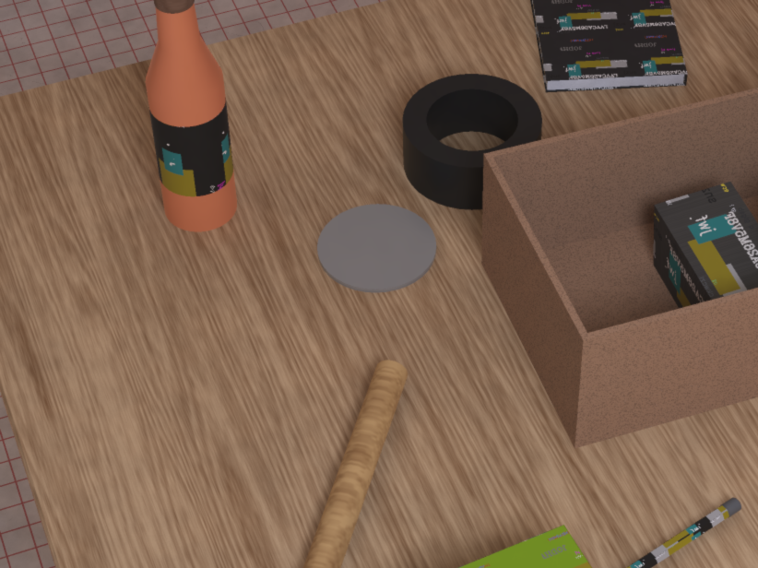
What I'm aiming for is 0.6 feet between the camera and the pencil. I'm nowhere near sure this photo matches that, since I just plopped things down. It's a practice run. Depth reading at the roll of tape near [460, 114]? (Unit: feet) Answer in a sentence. The depth of the roll of tape near [460, 114] is 5.4 feet.
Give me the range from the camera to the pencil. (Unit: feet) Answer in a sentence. The pencil is at a depth of 4.5 feet.
